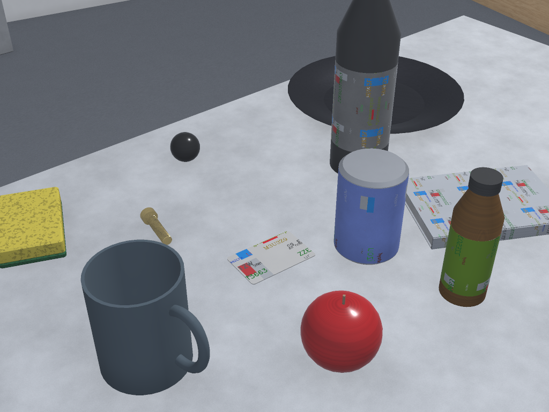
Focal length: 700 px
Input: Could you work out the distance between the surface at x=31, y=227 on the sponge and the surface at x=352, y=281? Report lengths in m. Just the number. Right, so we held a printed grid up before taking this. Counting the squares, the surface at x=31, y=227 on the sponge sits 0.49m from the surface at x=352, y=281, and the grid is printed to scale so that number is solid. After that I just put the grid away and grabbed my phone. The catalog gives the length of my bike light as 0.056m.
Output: 0.49
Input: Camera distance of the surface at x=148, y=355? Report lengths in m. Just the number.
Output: 0.813
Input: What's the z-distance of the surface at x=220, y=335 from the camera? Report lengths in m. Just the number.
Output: 0.93
